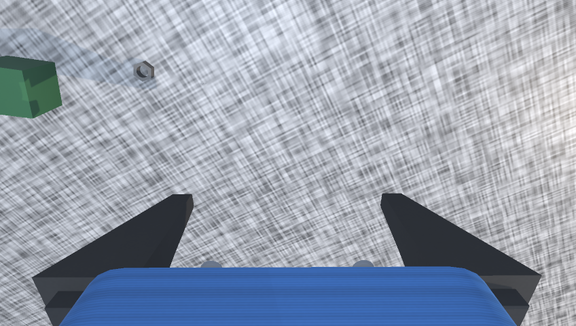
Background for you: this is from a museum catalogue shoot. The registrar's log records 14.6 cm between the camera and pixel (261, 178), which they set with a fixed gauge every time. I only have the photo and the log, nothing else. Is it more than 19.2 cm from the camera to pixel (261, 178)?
no
